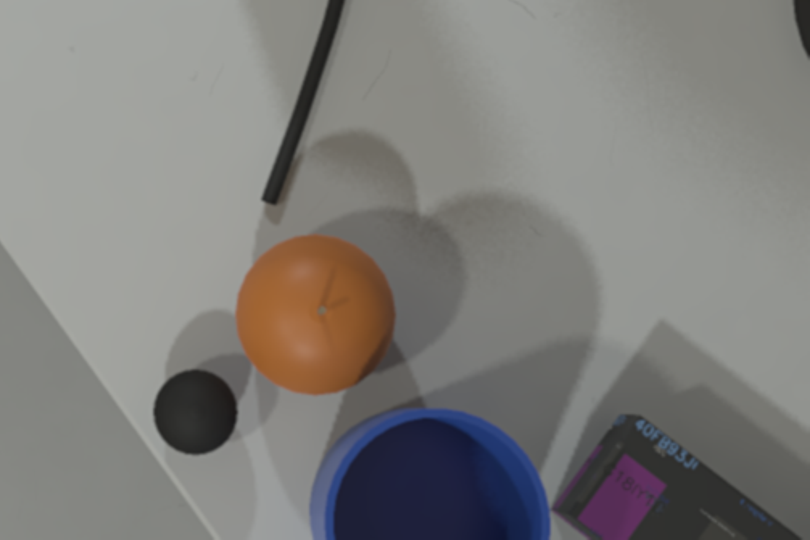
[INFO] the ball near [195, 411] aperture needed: 3.1 cm
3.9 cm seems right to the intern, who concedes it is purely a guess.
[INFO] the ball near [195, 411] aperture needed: 3.1 cm
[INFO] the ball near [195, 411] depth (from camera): 79.7 cm
